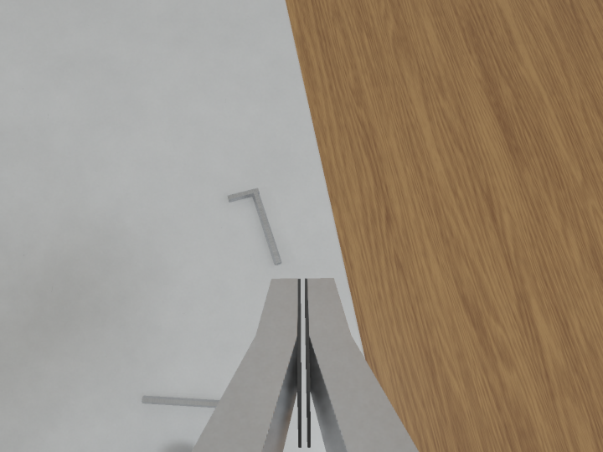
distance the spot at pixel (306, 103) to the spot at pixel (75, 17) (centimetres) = 26.3
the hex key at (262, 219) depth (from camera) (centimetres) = 41.9
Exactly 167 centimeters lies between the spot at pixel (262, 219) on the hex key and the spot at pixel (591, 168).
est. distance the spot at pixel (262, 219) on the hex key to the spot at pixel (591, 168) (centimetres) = 167
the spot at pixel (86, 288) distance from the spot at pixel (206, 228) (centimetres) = 11.5
